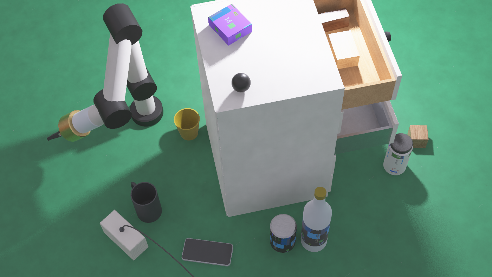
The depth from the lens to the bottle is 1.9 metres.
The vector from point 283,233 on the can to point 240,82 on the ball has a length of 0.5 metres.
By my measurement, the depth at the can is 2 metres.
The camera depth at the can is 2 metres.
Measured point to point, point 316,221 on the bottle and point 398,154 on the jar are 0.4 metres apart.
